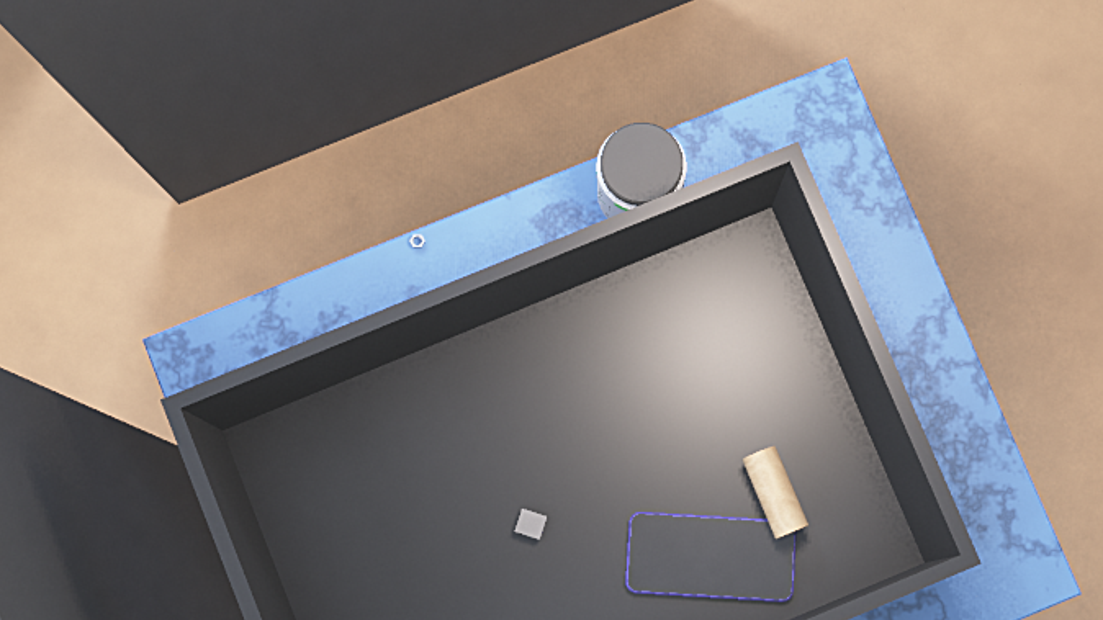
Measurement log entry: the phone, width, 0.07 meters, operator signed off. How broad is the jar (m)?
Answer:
0.08 meters wide.
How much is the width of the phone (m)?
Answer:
You said it's 0.07 meters.
